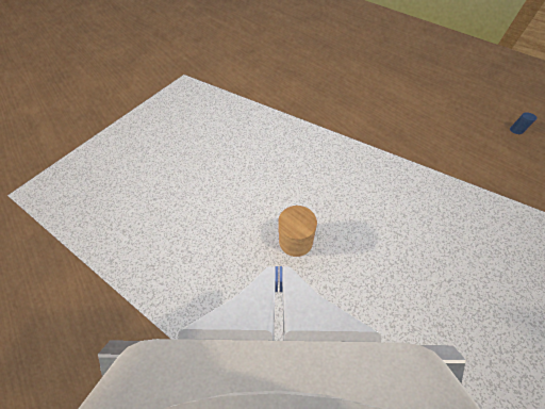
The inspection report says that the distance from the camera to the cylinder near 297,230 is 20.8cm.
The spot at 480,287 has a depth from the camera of 21.3cm.
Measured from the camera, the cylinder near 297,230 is 20.8cm away.
